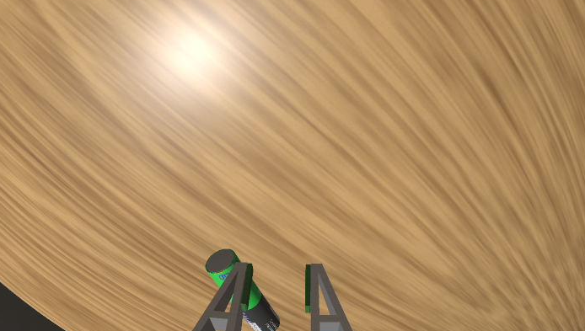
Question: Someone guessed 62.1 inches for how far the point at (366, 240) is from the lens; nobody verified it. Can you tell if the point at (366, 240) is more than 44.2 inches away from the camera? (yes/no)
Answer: no

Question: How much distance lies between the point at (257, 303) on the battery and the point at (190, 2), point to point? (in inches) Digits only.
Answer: 6.2

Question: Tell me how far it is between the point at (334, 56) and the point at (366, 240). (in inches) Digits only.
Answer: 3.8

